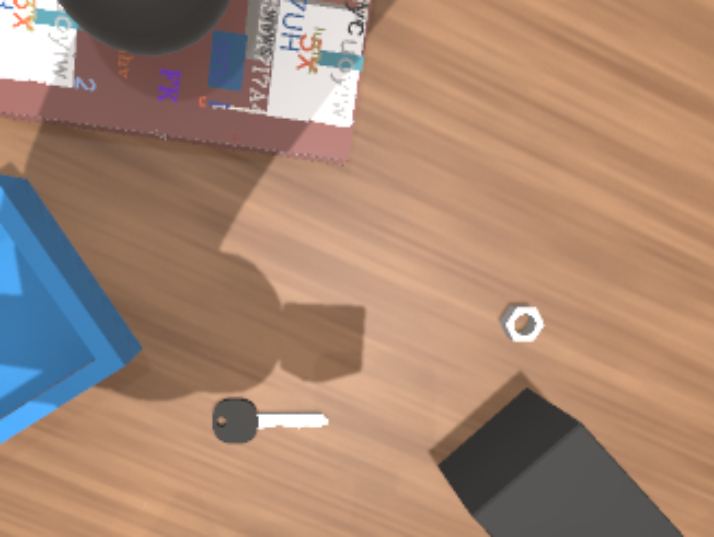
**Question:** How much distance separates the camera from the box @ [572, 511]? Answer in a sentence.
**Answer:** The depth at the box @ [572, 511] is 8 inches.

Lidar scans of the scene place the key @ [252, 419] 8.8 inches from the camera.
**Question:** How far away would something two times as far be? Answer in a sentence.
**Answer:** Going by the figure you gave, it's 17.6 inches.

